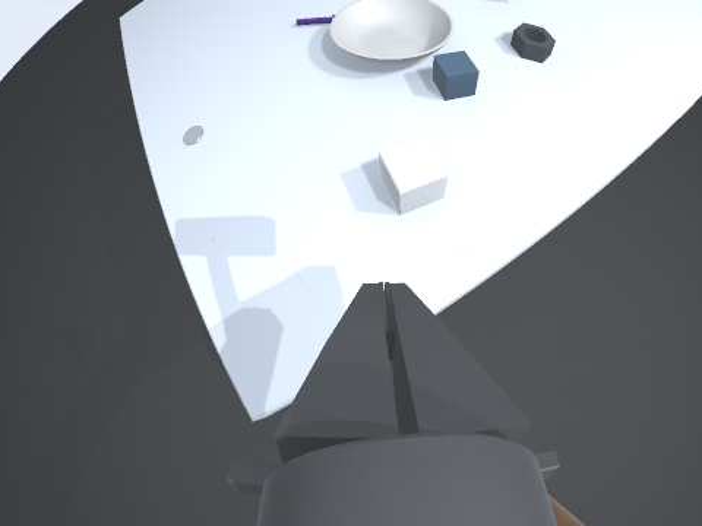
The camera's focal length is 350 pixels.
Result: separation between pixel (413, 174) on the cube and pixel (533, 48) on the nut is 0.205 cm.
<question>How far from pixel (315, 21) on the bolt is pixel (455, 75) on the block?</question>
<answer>roughly 0.184 metres</answer>
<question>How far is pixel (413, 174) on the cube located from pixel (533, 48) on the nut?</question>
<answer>It looks closer to 0.205 metres, so I'd double-check that 0.205 cm.</answer>
